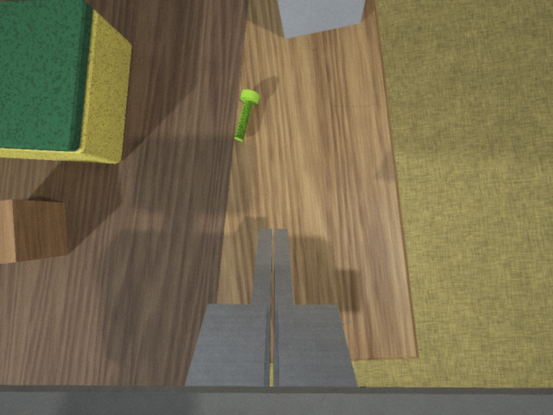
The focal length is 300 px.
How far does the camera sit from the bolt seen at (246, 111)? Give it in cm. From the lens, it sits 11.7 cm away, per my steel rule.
11.7 cm.

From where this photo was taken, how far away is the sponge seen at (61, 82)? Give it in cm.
10.3 cm from the camera.

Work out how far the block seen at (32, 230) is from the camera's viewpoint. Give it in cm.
Depth: 11.6 cm.

